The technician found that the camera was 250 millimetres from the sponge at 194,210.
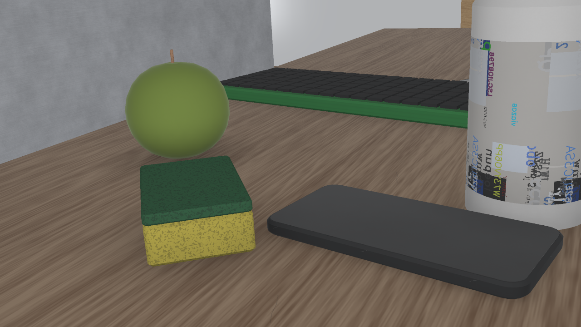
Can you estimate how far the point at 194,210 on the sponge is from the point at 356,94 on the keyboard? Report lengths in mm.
Roughly 274mm
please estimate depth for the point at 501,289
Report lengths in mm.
Roughly 214mm
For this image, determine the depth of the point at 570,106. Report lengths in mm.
Roughly 250mm
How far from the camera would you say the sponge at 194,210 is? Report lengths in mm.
250mm
